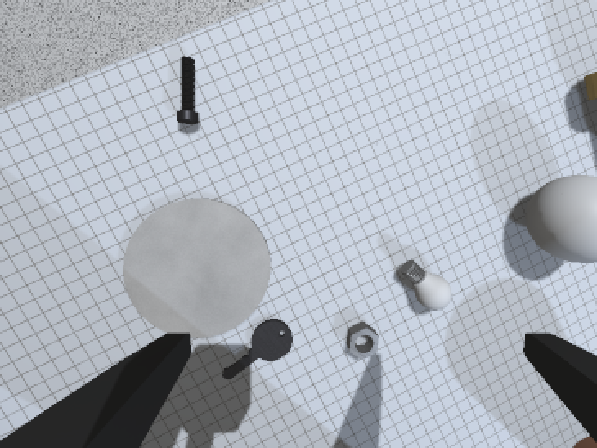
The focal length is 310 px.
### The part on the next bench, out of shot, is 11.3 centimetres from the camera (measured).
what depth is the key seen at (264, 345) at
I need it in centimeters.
21.3

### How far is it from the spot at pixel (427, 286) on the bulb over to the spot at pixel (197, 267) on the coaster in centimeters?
14.7

